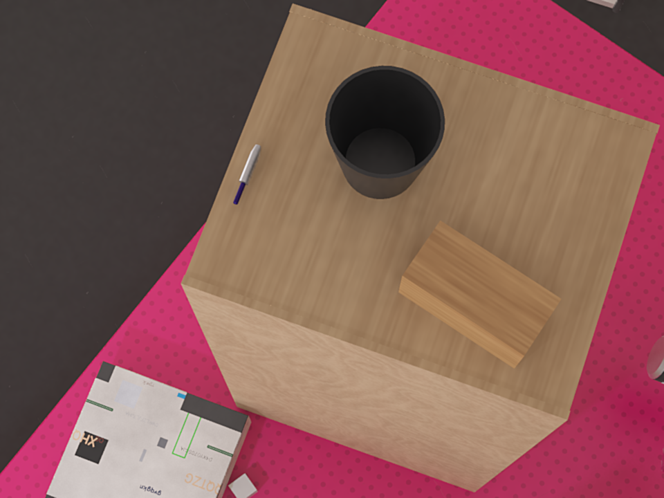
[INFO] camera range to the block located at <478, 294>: 37.6 inches
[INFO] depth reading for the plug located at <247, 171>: 40.3 inches
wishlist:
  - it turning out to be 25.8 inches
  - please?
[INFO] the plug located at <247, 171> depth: 40.3 inches
